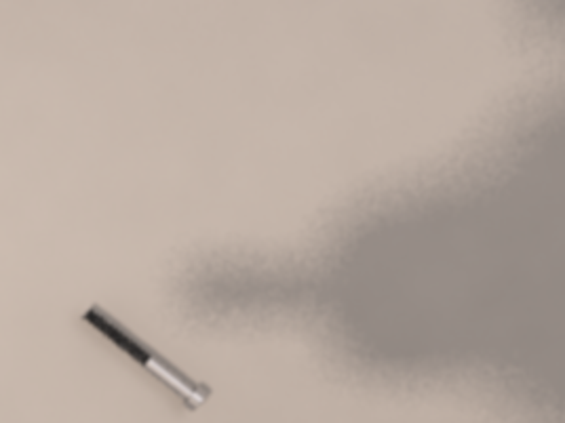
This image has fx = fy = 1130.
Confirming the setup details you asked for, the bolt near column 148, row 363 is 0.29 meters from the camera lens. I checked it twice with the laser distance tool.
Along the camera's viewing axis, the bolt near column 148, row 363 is 0.29 meters out.
